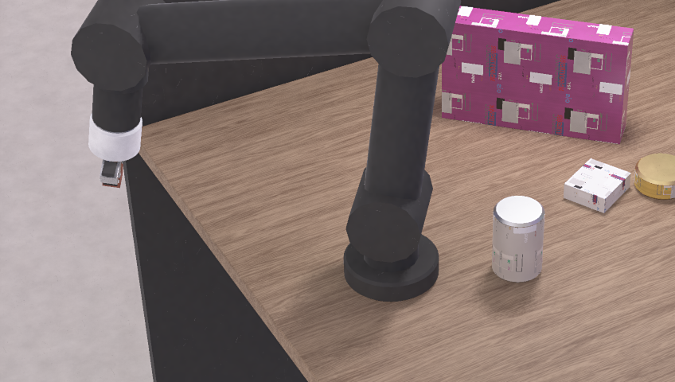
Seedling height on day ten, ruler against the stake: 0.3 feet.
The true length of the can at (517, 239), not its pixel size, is 0.4 feet.
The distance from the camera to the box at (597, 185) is 8.2 feet.
